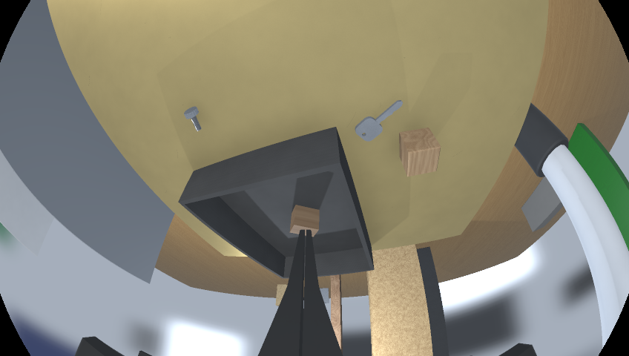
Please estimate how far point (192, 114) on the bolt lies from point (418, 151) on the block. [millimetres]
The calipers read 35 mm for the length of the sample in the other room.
approximately 211 mm
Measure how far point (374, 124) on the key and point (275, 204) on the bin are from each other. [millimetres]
approximately 169 mm
